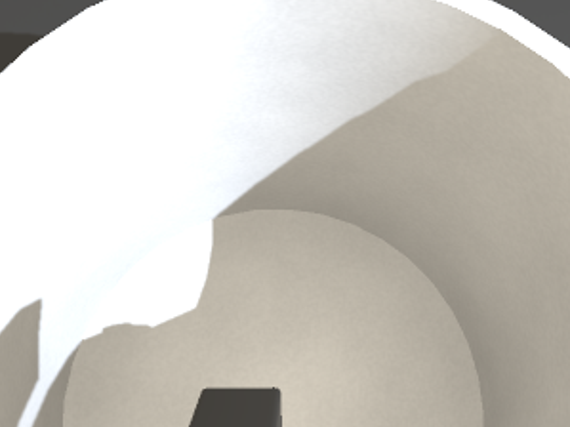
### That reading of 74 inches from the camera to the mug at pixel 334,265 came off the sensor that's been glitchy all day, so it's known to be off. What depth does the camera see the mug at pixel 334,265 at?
6.5 inches

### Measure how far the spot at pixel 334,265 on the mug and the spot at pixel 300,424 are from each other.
1.2 inches

